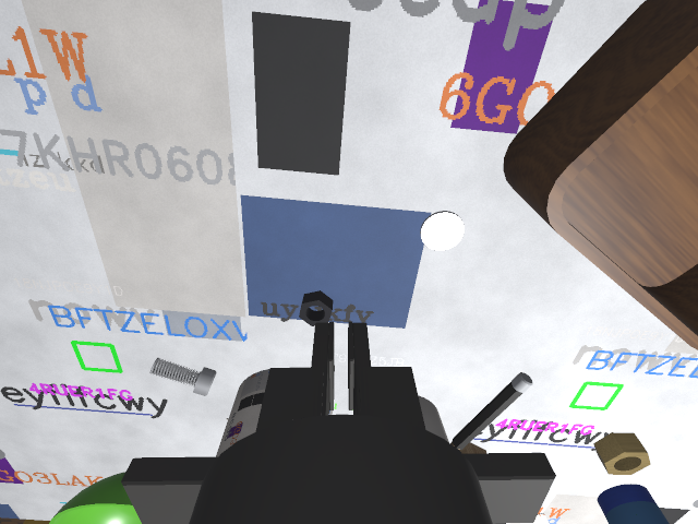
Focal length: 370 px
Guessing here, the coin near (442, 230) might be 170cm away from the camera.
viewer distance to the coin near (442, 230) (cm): 20.8
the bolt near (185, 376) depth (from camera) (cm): 26
